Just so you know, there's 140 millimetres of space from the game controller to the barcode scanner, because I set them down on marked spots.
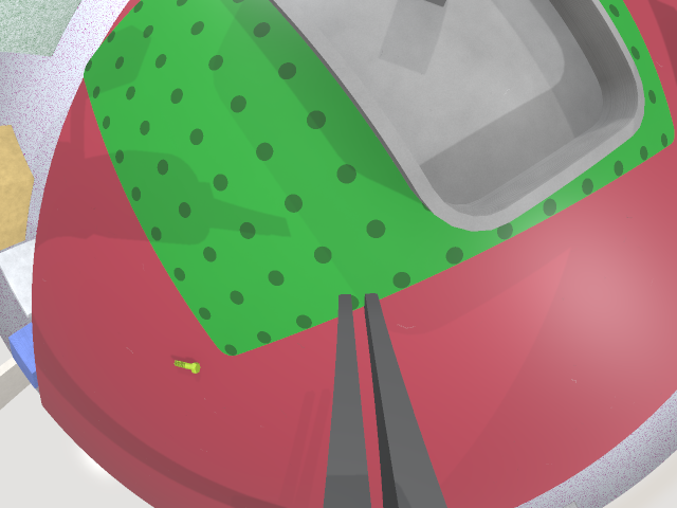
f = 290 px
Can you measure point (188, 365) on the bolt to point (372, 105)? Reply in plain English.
Roughly 253 millimetres in a straight line.
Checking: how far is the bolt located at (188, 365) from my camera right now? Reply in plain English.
229 millimetres.
